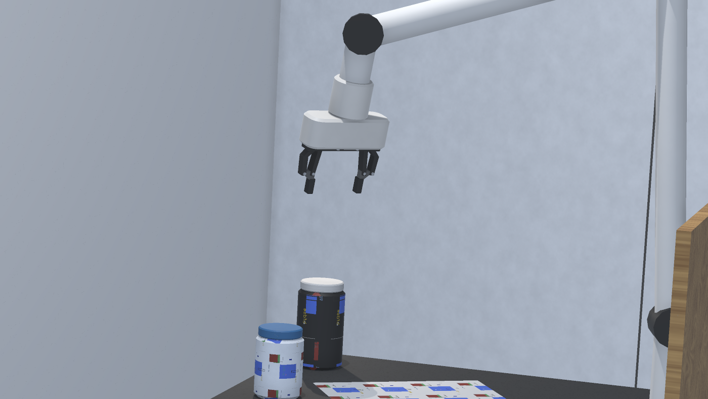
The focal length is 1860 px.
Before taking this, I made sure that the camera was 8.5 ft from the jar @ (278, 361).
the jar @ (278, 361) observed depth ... 8.5 ft
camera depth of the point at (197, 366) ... 17.9 ft
